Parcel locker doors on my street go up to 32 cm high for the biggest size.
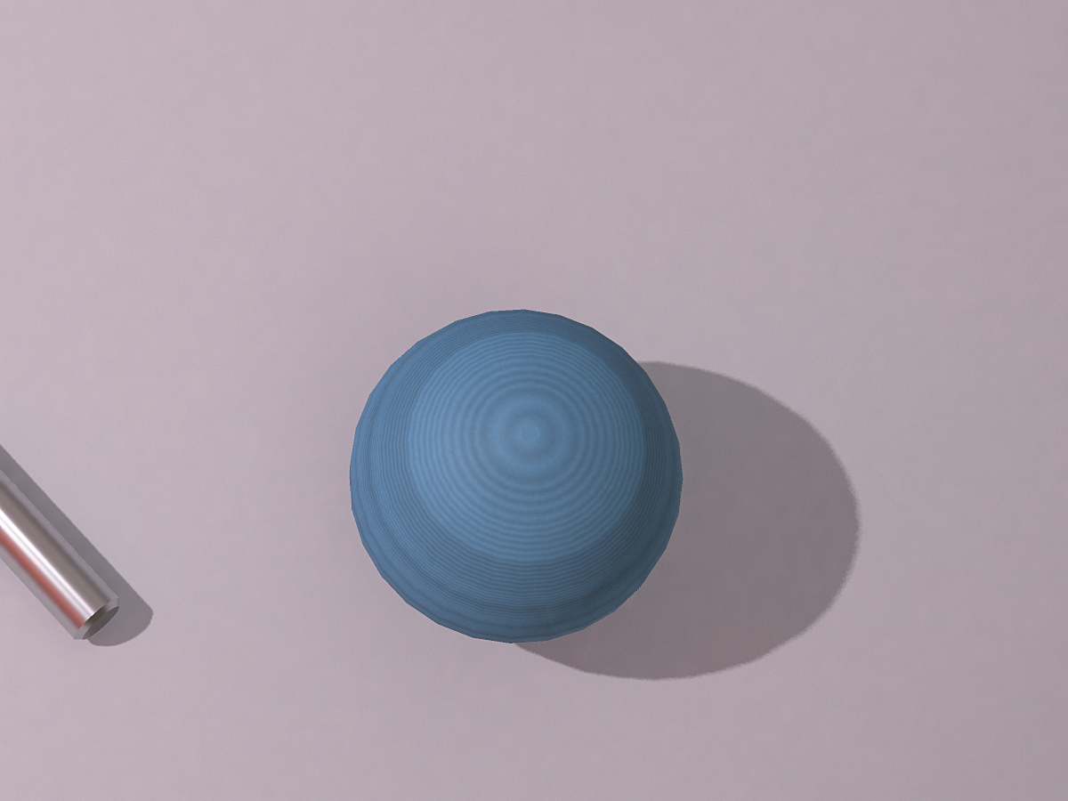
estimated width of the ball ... 6 cm
